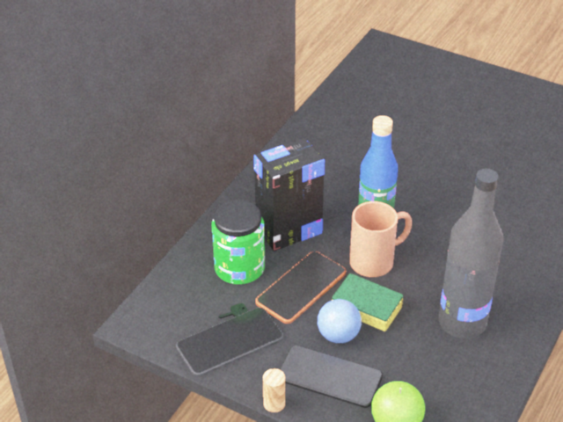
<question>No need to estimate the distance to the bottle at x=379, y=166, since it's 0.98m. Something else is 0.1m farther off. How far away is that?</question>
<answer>1.08m</answer>
